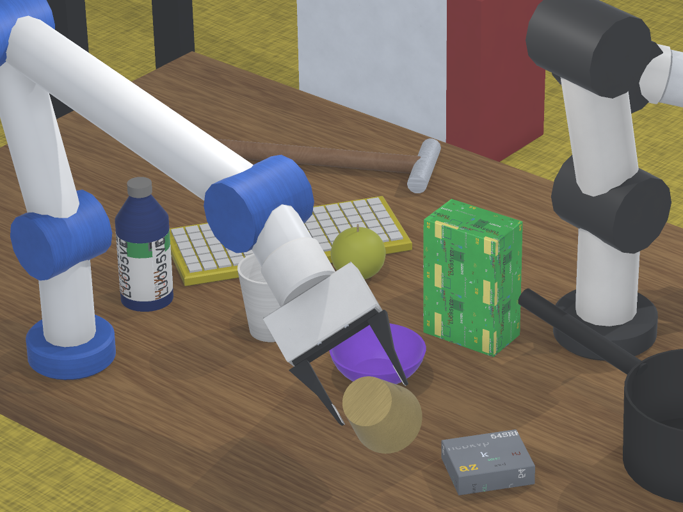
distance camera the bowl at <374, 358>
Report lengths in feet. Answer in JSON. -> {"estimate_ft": 9.3}
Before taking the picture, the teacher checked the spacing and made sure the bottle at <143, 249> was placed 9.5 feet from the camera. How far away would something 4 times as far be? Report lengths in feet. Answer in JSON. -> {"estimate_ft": 38}
